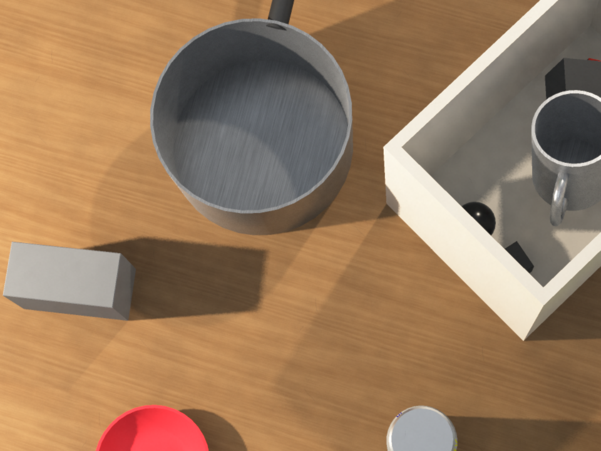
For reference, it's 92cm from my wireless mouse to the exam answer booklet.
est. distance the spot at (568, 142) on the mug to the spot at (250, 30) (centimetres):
34
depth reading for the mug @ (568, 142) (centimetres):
142
